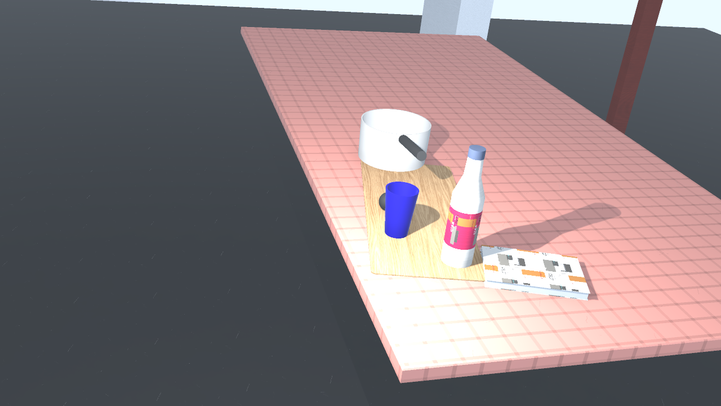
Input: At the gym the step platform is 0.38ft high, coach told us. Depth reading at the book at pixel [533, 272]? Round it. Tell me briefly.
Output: Estimated at 4ft.
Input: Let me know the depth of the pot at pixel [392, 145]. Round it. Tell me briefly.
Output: Maybe 6ft.
